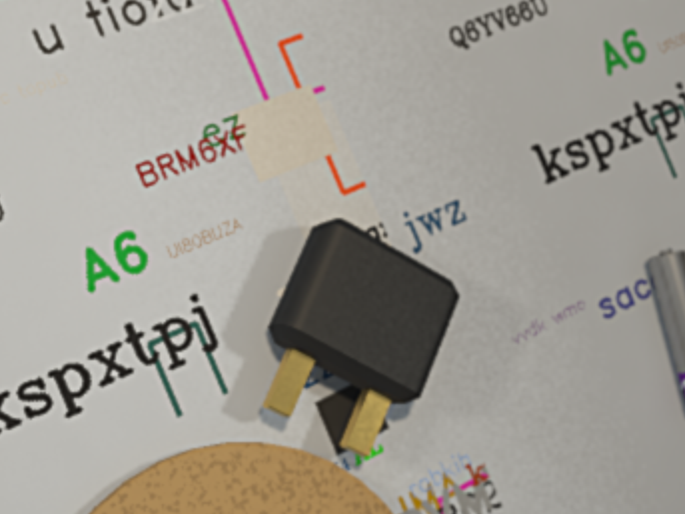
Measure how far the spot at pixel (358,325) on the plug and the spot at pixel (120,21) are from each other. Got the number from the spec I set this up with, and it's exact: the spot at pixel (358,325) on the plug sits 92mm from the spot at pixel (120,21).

92mm

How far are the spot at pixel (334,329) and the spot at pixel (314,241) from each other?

22mm

